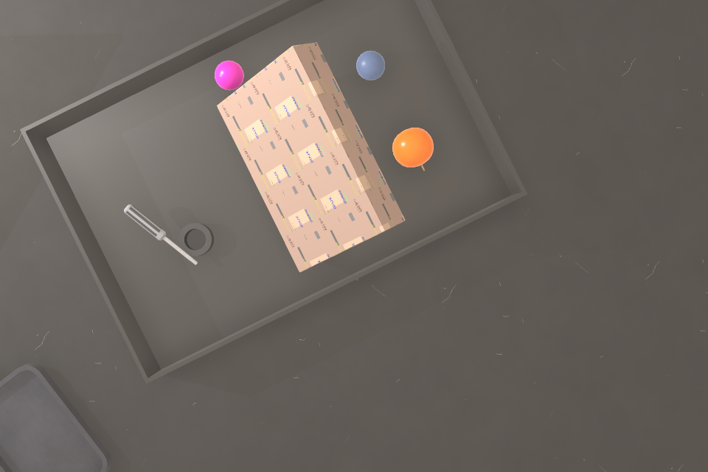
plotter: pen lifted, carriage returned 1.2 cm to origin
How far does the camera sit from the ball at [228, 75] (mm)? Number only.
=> 1093
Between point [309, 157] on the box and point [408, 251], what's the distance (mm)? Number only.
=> 193
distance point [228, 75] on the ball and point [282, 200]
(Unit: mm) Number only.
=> 200
